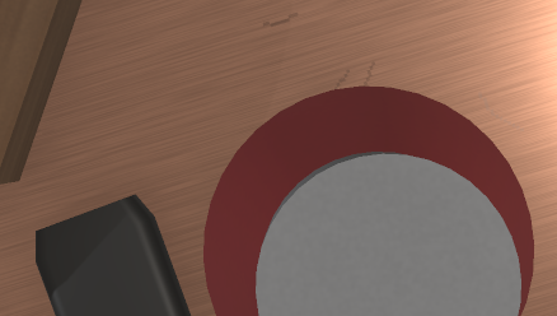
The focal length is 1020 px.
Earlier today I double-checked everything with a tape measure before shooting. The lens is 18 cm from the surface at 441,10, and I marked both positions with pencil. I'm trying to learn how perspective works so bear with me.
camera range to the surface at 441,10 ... 18 cm
